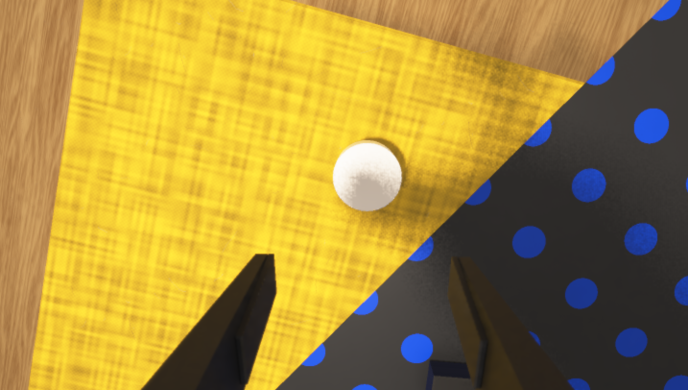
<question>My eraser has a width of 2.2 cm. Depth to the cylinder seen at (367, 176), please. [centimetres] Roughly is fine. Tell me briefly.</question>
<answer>The distance from the camera to the cylinder seen at (367, 176) is 24 cm.</answer>
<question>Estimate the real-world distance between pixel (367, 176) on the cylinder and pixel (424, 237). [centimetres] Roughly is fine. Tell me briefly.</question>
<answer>Going straight from pixel (367, 176) on the cylinder to pixel (424, 237) covers 6 cm.</answer>
